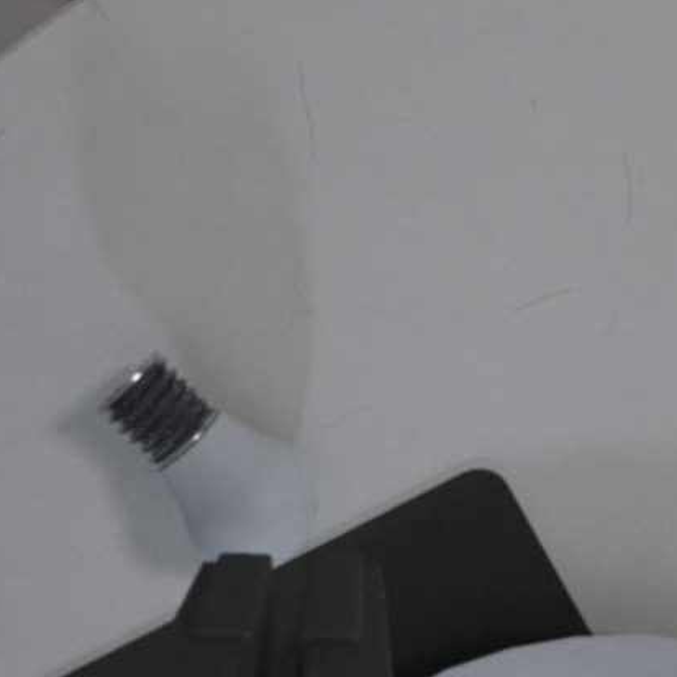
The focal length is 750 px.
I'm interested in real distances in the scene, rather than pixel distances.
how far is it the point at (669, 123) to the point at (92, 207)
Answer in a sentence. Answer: Measured point to point, the point at (669, 123) and the point at (92, 207) are 17.2 centimeters apart.
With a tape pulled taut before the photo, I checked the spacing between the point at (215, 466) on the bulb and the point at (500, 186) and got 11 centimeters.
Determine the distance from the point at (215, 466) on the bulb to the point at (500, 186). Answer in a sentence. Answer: The distance from the point at (215, 466) on the bulb to the point at (500, 186) is 11 centimeters.
